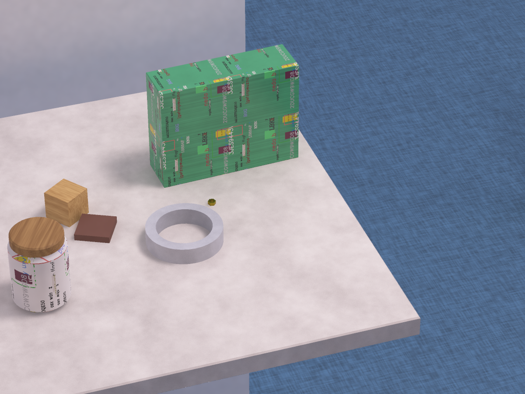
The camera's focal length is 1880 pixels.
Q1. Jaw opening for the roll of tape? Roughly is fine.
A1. Approximately 0.1 m.

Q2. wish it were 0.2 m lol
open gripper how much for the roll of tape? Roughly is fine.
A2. Approximately 0.1 m.

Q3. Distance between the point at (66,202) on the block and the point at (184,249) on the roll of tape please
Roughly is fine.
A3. Approximately 0.2 m.

